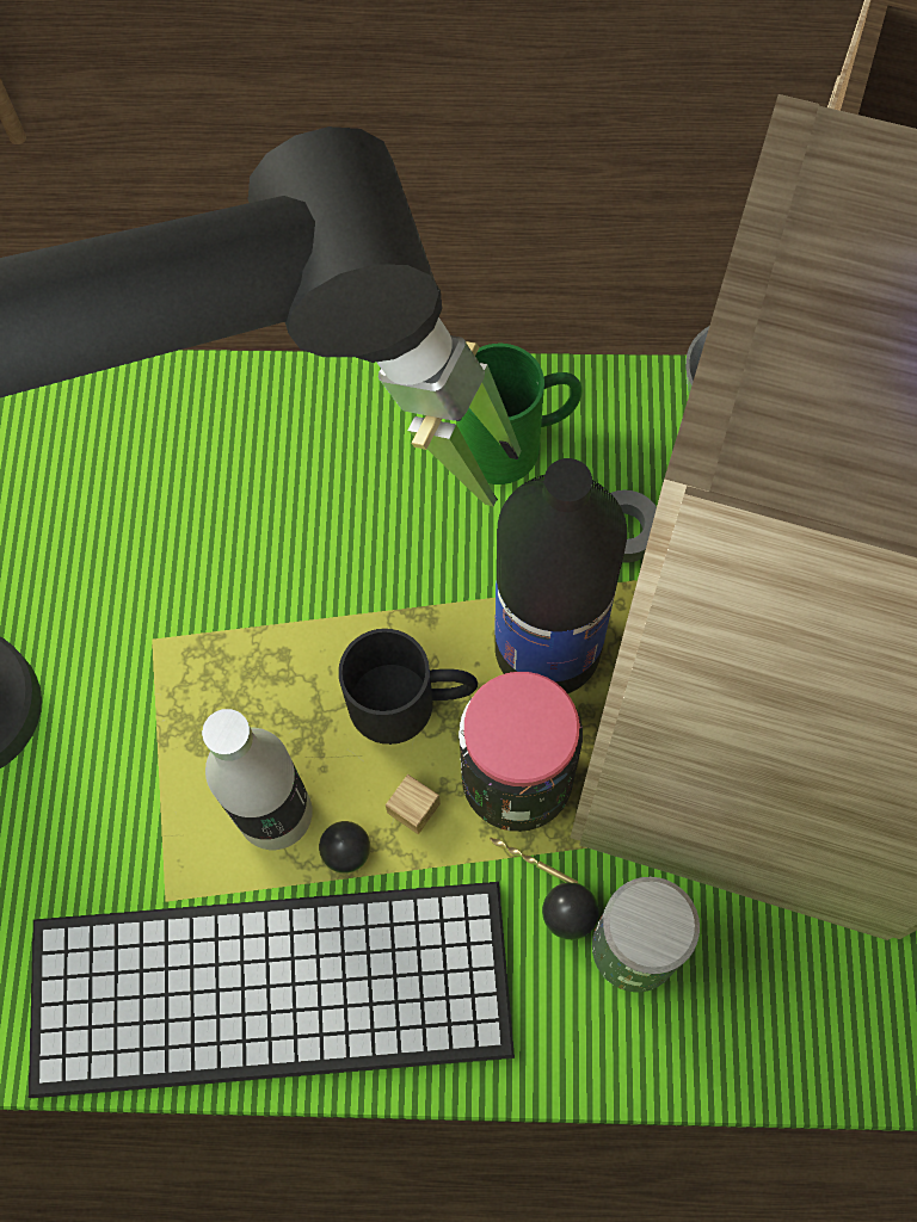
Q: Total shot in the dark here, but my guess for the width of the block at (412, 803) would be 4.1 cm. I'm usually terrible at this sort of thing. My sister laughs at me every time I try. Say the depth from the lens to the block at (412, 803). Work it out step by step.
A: Physical size ≈ 3.2 cm
Edge pixels: (396, 792), (430, 816)
Size in pixels = √((430 - 396)² + (816 - 792)²) = 42 px
Focal length ≈ 1440 px
Distance = focal length · physical size / size in pixels = 1440 · 3.2 / 42 = 109.7 cm
